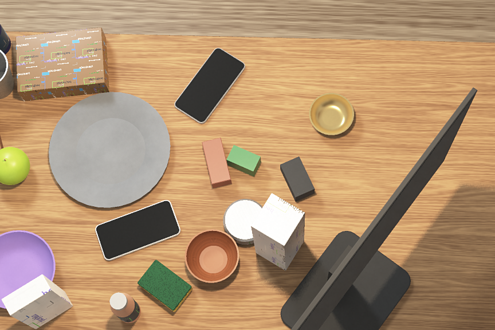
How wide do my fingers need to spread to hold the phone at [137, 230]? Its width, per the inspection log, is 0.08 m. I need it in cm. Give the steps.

Physical size ≈ 8.0 cm (given)
Answer: 8.0 cm
